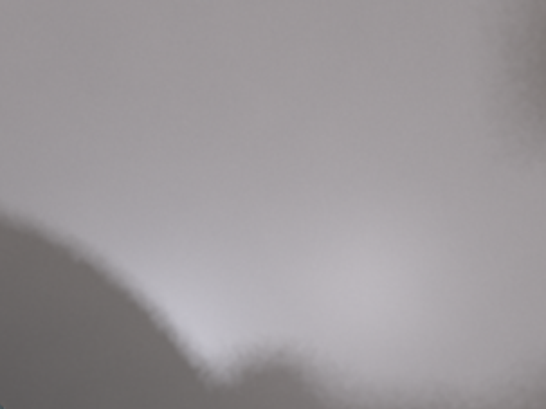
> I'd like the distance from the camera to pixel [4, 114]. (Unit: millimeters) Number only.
189
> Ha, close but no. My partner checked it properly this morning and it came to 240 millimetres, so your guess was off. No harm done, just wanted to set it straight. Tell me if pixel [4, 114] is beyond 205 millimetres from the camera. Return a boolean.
True
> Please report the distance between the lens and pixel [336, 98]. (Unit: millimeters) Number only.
227
